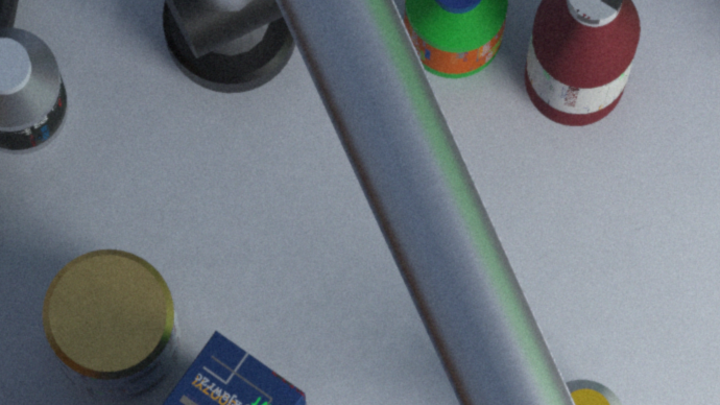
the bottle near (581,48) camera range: 250 centimeters.
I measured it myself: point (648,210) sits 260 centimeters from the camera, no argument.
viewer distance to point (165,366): 254 centimeters.
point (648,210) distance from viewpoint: 260 centimeters.
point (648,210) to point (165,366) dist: 30 centimeters.
